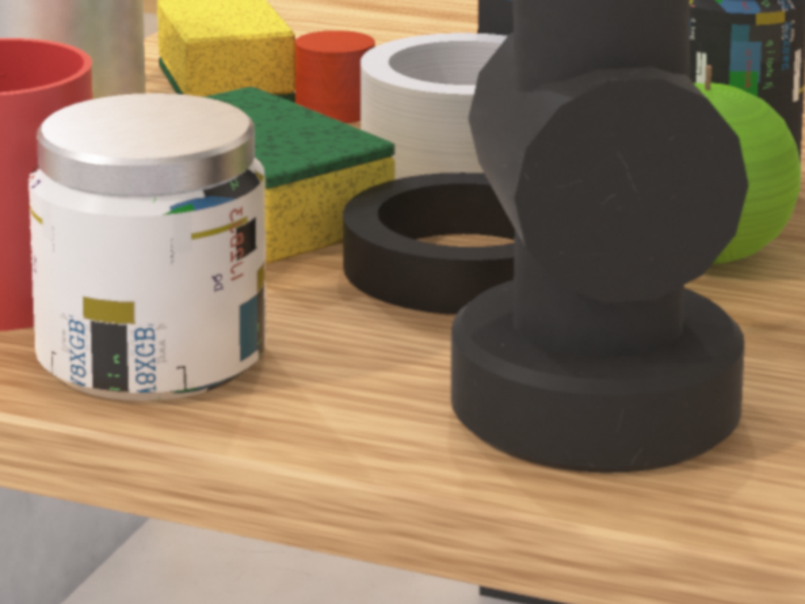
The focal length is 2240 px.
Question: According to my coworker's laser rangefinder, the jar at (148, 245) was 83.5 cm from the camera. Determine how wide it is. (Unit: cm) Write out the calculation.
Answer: Distance ≈ 83.5 cm, as given
Edge pixels: (31, 251), (264, 242)
Size in the image = sqrt((264 - 31)^2 + (251 - 242)^2) = 233 px
Actual size = distance * size in the image / focal length = 83.5 * 233 / 2240 = 8.7 cm
